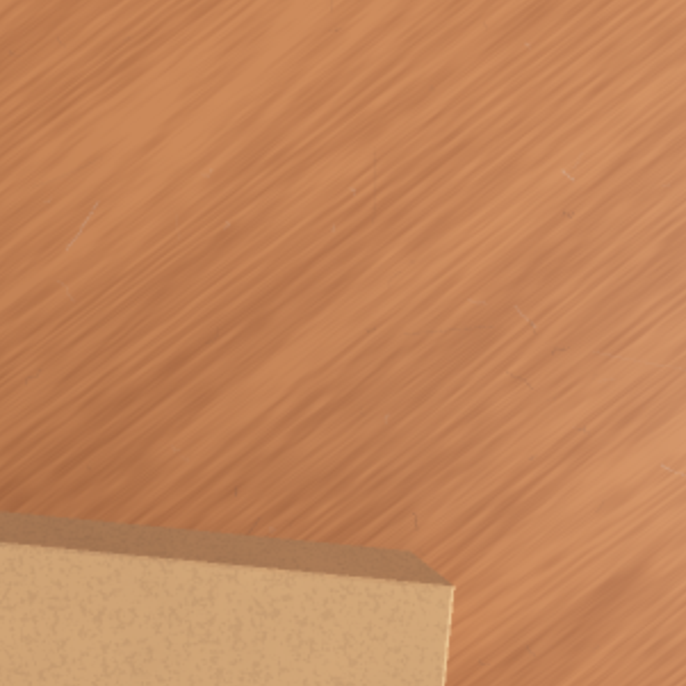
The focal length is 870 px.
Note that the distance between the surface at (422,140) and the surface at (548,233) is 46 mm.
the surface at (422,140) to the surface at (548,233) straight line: 46 mm
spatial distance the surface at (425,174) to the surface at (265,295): 59 mm
